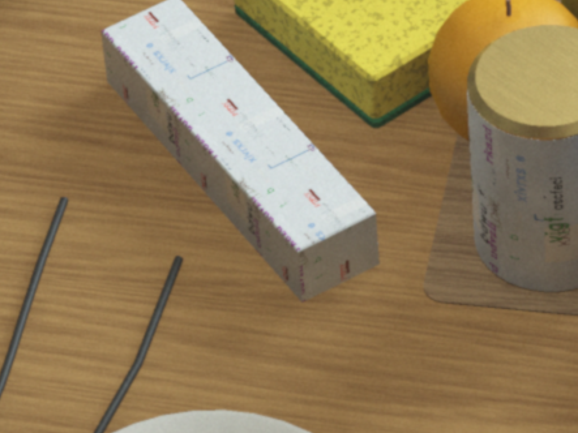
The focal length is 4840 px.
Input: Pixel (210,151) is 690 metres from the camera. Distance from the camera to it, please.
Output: Roughly 2.29 metres. The 690 metres figure must have the wrong number or unit.
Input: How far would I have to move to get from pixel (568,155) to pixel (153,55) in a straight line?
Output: 0.25 metres
